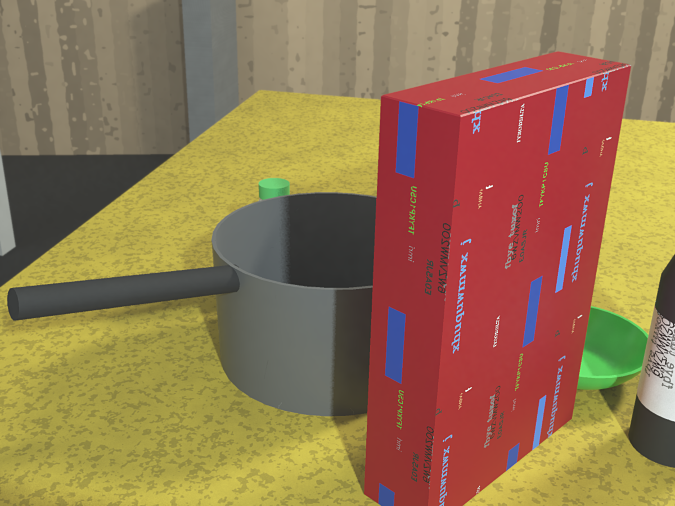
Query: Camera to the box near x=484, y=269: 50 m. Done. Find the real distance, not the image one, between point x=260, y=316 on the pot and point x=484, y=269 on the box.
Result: Somewhere around 21.1 centimeters.
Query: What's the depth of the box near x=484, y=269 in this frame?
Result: 50 m can't be right. It looks like about 49.8 centimeters.
